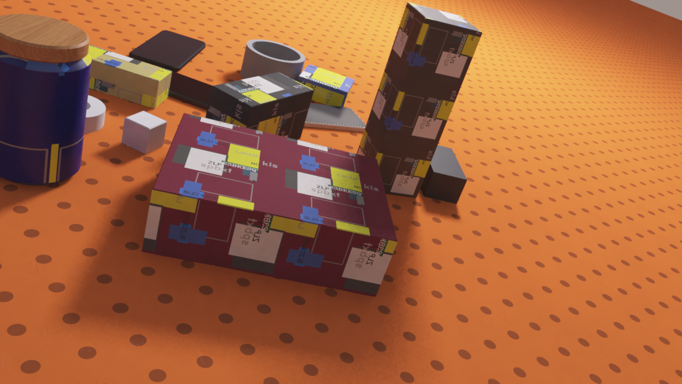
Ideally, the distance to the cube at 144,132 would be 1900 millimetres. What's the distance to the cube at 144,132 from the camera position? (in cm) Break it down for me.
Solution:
Actual size ~ 4.5 cm
Opposite edges: (124, 123), (163, 141)
Size in pixels = sqrt((163 - 124)**2 + (141 - 123)**2) = 43 px
Focal length ~ 620 px
Distance = focal length * actual size / size in pixels = 620 * 4.5 / 43 = 64.9 cm
